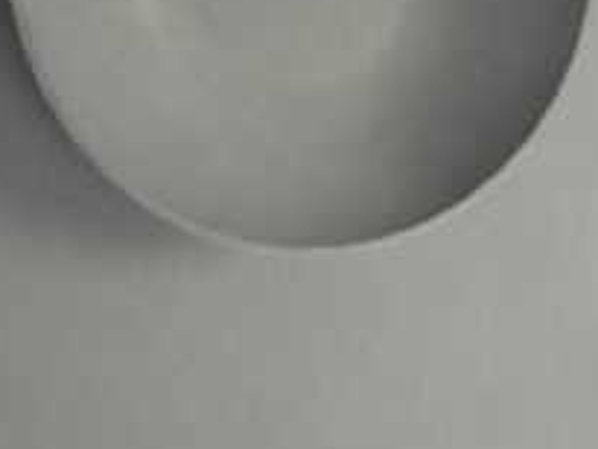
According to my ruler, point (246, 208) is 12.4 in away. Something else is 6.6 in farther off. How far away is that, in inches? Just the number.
19
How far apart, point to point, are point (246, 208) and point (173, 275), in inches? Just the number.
2
